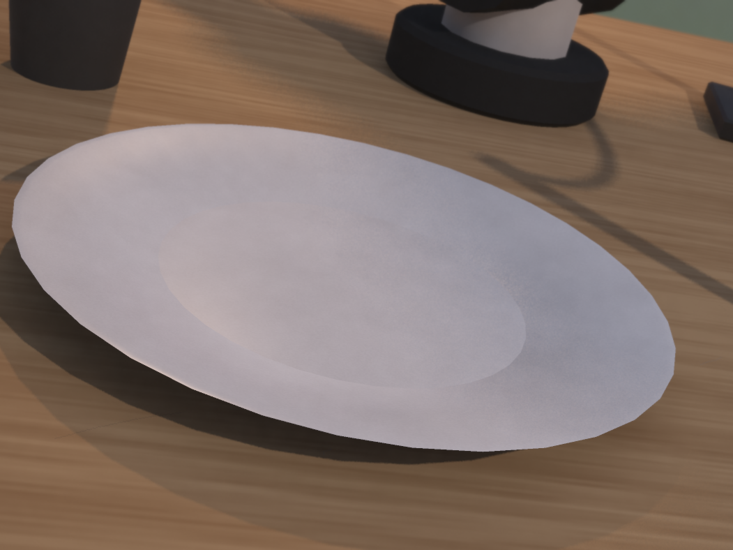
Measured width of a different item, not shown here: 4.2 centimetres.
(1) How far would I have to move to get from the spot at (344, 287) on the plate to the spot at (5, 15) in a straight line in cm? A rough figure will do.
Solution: Roughly 33 centimetres
